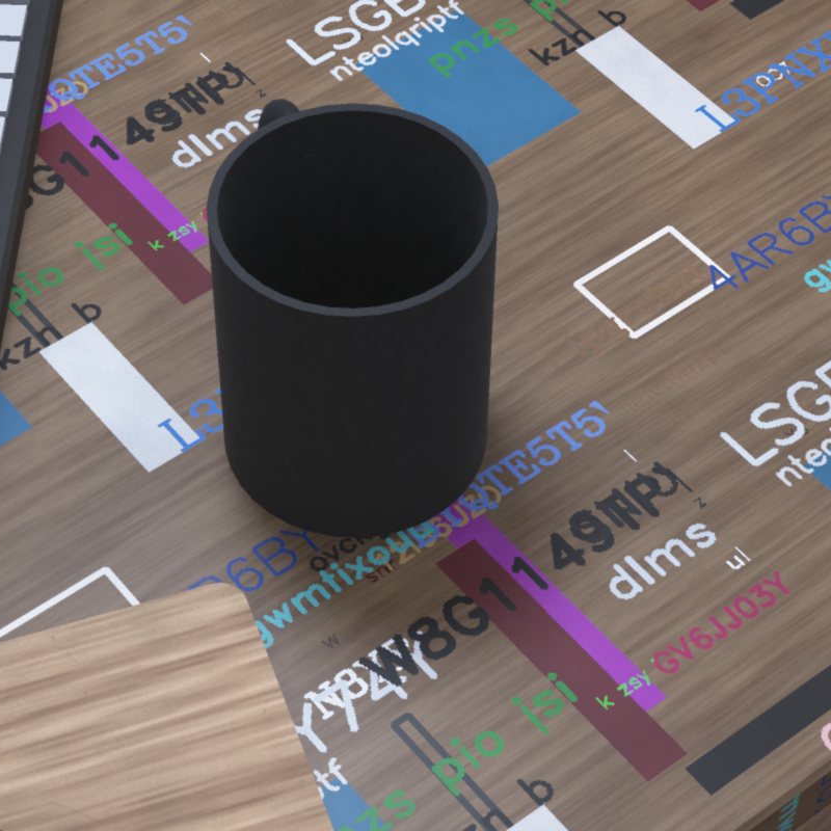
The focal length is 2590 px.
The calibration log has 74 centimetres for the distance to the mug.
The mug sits 74 centimetres from the camera.
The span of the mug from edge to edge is 8.2 centimetres.
